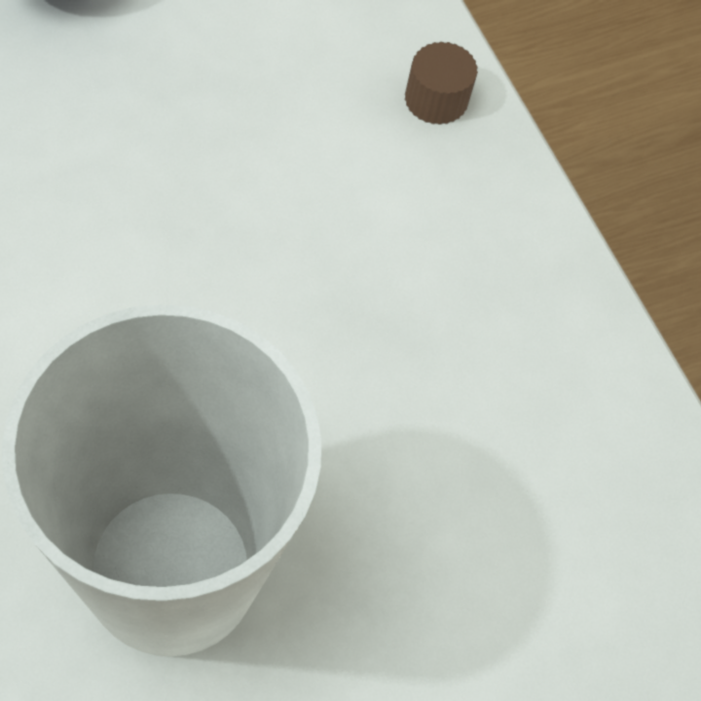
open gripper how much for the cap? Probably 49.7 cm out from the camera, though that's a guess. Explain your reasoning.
Depth ≈ 44.8 cm
Edges: (409, 74), (471, 92)
Size in pixels = √((471 - 409)² + (92 - 74)²) = 65 px
Focal length ≈ 1260 px
Physical size = depth × size in pixels / focal length = 44.8 × 65 / 1260 = 2.3 cm
